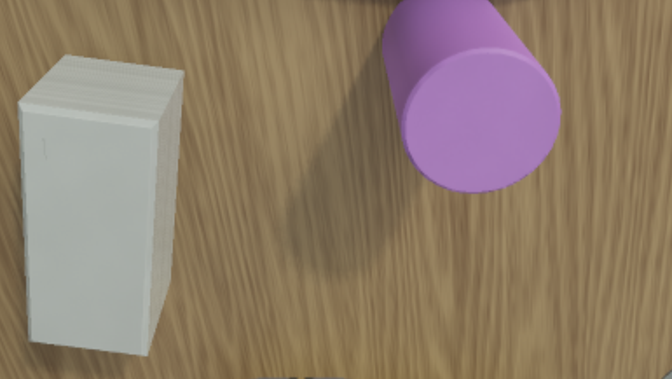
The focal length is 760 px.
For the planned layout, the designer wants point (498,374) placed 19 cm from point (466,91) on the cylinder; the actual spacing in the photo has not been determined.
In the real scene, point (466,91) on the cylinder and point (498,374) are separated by 12.9 cm, point to point.
